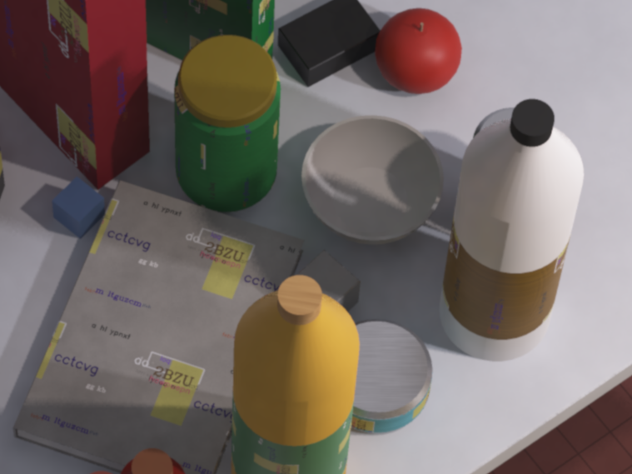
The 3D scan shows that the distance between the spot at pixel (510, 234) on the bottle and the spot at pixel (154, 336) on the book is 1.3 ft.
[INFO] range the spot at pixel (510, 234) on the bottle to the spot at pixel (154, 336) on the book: 1.3 ft
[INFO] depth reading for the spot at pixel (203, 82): 9.1 ft
